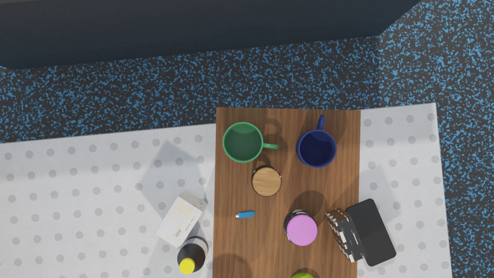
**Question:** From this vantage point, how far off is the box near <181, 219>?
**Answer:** 137 cm

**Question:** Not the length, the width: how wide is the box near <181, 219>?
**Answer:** 6 cm

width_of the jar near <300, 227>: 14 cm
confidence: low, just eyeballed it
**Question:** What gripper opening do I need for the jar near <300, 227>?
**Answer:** 8 cm

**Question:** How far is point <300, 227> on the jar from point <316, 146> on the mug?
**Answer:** 21 cm

